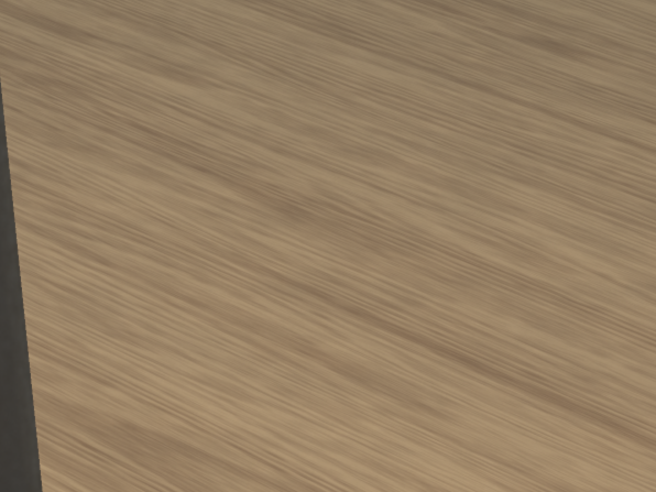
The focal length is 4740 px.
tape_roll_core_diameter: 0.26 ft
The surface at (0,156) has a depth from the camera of 4.1 ft.
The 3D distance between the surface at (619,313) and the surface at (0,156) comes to 3 ft.
